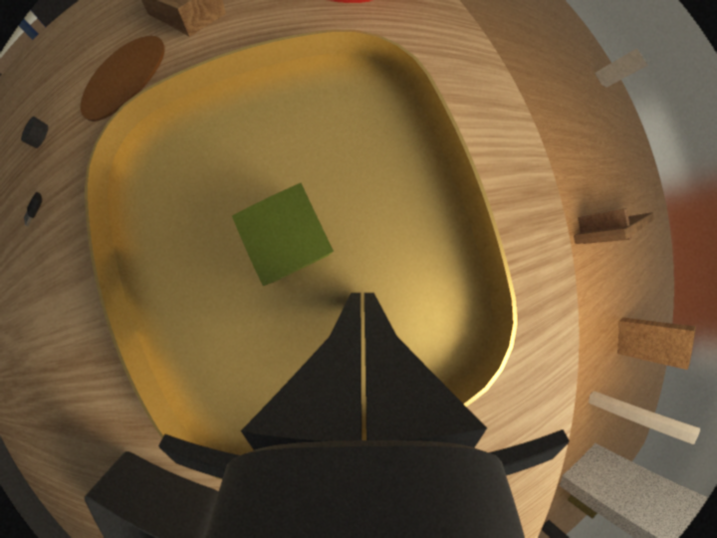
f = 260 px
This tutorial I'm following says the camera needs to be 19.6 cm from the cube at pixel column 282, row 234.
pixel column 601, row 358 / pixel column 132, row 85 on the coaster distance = 223.3 cm.
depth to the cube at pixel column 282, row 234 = 10.7 cm.
